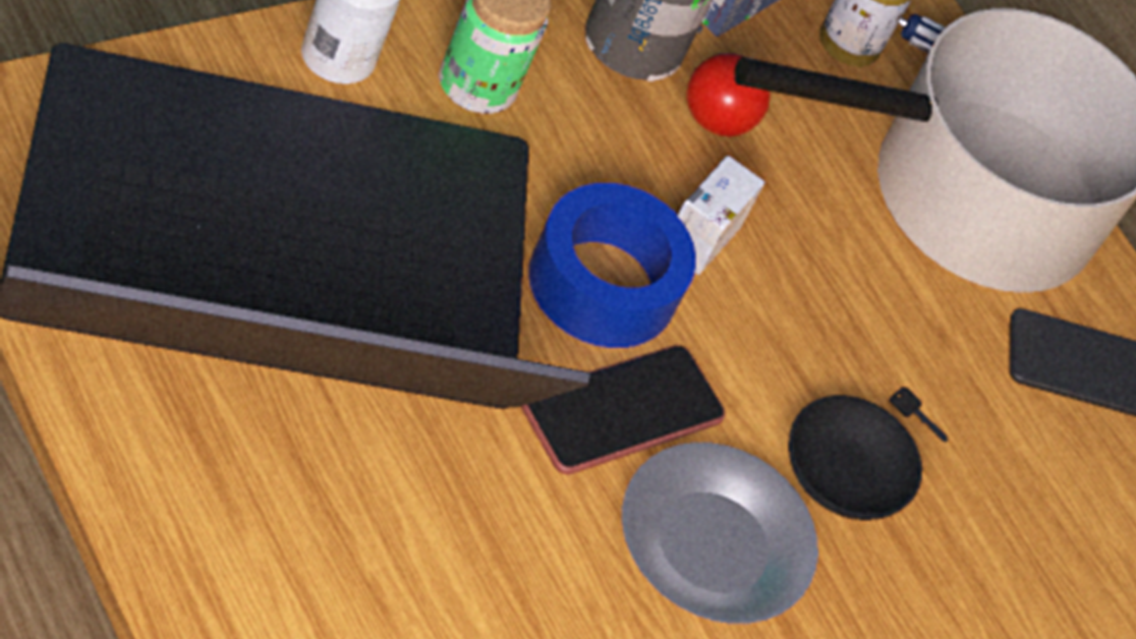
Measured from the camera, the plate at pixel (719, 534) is 6 feet away.
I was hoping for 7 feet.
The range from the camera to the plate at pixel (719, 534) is 6 feet.
